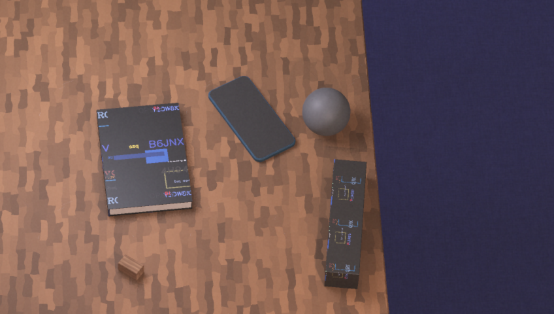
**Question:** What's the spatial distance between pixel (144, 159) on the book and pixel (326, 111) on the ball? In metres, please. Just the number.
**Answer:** 0.27

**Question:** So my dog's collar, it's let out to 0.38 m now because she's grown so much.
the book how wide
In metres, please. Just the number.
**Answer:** 0.12

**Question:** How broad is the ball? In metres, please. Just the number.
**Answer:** 0.07

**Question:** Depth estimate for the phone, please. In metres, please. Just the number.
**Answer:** 3.51

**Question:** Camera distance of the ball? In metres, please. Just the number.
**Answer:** 3.45

